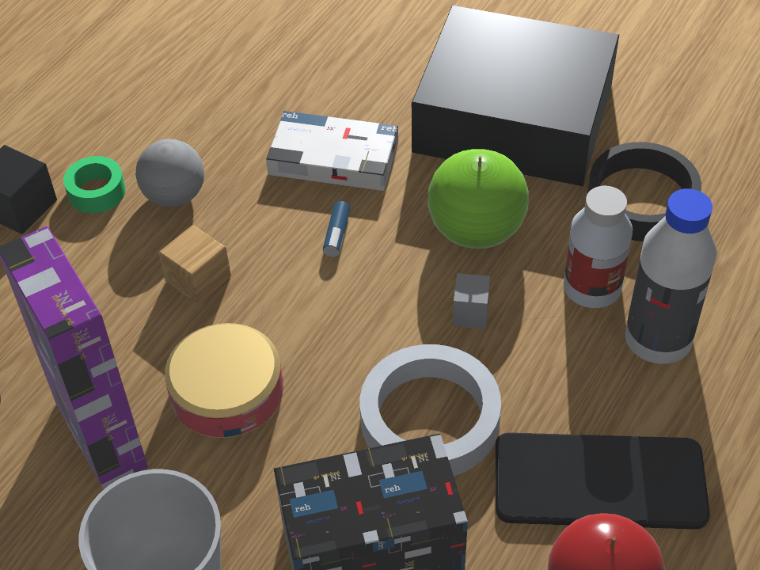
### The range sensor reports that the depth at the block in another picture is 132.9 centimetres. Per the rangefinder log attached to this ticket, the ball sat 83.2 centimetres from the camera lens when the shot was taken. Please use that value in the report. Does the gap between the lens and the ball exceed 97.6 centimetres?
no

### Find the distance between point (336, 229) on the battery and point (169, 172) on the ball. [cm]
11.2

